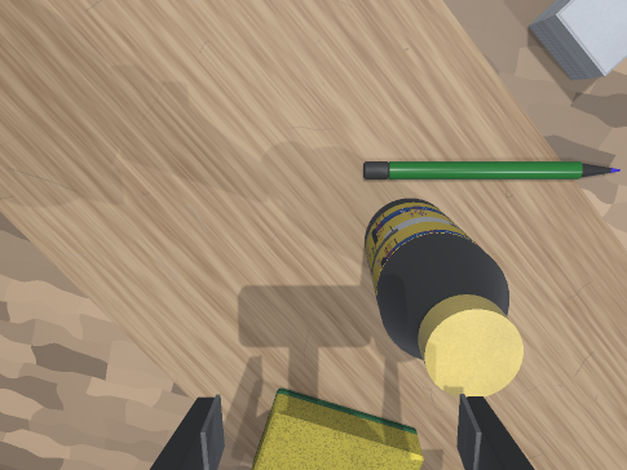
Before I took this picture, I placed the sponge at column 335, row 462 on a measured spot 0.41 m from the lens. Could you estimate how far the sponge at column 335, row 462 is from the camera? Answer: 0.41 m.
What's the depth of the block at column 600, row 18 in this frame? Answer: 0.32 m.
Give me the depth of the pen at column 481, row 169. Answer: 0.38 m.
